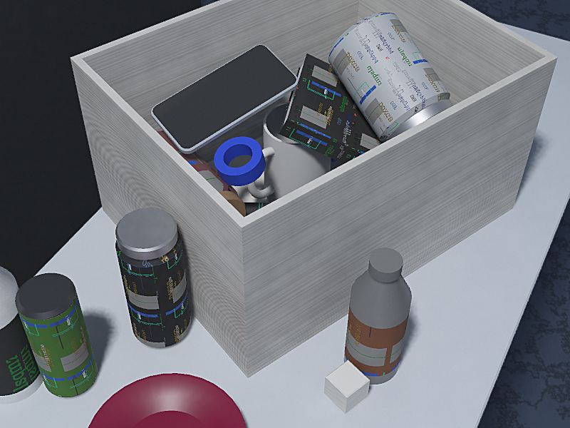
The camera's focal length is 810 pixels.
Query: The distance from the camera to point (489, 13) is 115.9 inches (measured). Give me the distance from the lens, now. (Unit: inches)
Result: 115.9 inches.
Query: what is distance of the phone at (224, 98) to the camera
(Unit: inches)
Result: 35.1 inches.
